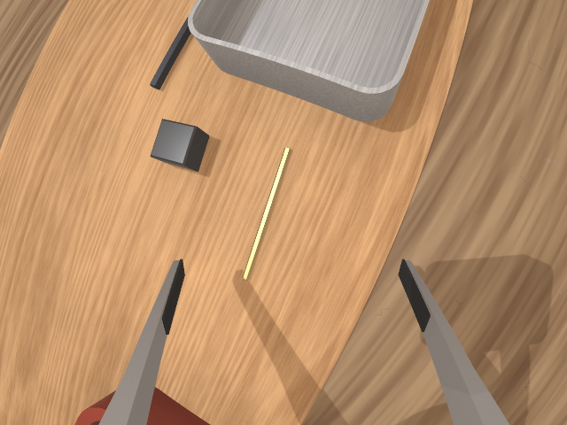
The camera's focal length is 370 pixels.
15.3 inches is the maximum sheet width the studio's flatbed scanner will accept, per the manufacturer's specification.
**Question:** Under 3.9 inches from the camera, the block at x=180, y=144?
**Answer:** no

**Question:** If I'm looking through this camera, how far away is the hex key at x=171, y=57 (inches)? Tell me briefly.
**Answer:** 6.6 inches, roughly.

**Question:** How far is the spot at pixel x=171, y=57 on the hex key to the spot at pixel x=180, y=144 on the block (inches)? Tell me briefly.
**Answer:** Just about 2.1 inches.

